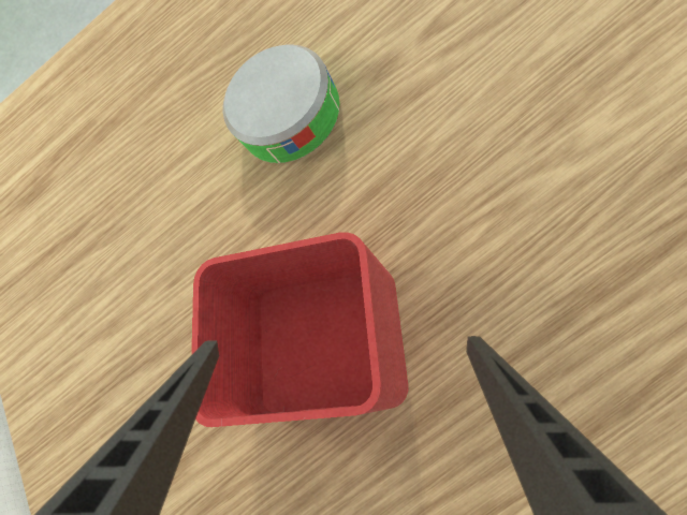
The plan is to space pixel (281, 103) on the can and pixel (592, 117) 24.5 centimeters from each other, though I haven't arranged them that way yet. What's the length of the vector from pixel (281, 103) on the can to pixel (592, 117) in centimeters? 20.4 centimeters
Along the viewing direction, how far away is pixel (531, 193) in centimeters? 26.8 centimeters
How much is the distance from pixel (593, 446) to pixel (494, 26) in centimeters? 31.7 centimeters
